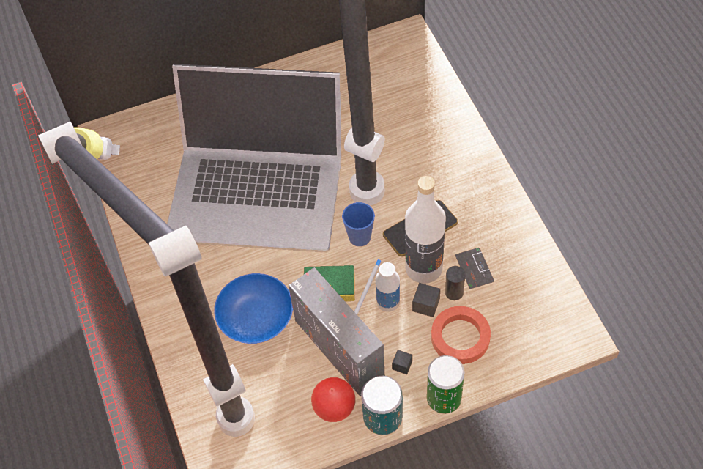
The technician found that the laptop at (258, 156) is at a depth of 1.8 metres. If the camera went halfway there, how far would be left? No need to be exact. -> 0.9 metres
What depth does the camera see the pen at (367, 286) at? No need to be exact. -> 1.7 metres
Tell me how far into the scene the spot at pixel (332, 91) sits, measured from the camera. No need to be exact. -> 1.7 metres
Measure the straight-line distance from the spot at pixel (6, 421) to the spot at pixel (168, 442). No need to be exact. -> 0.4 metres
